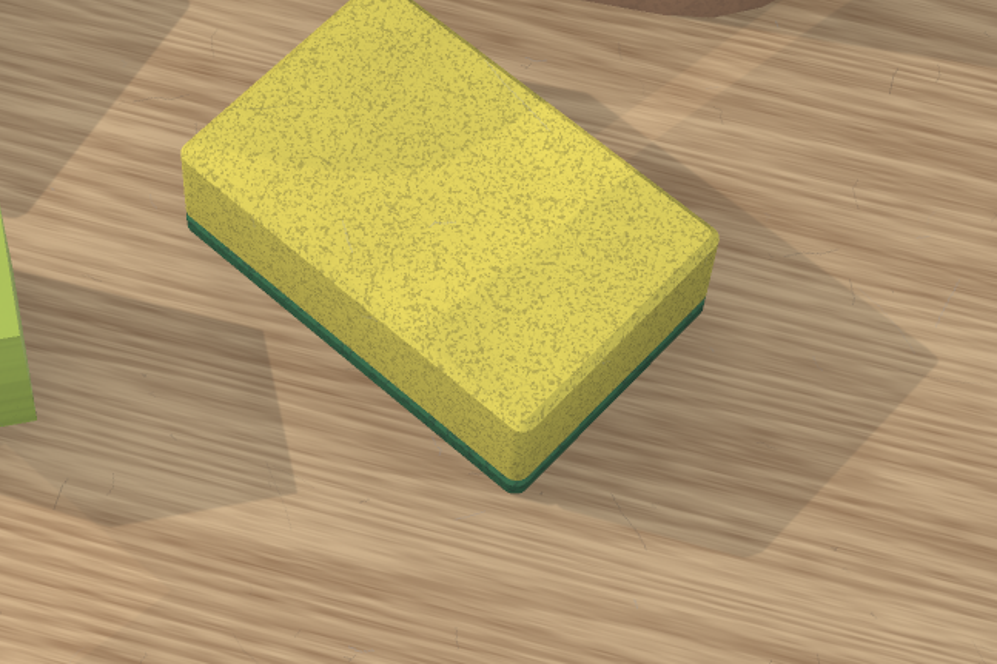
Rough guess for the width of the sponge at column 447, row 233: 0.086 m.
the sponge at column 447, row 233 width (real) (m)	0.075
